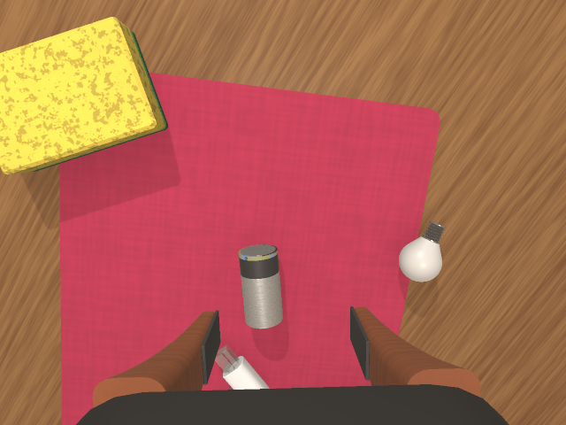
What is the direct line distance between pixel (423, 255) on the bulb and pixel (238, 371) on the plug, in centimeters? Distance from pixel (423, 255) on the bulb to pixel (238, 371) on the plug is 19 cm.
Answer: 19 cm
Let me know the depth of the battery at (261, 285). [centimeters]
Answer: 27.7 cm
